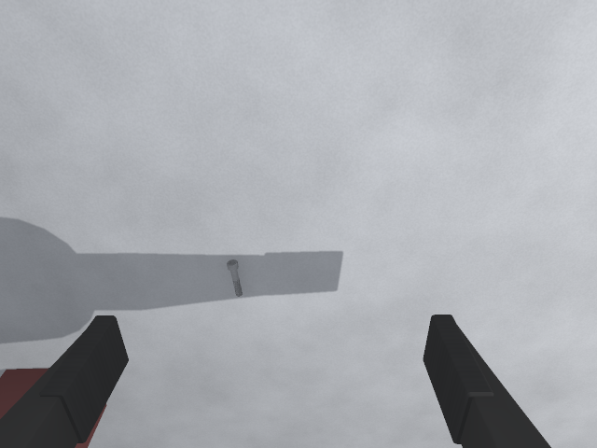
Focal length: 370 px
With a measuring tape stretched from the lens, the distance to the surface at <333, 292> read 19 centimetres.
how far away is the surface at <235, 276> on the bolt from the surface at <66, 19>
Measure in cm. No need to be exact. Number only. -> 12
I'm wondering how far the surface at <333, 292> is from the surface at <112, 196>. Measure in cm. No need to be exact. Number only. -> 11
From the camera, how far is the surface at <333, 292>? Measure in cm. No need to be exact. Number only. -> 19
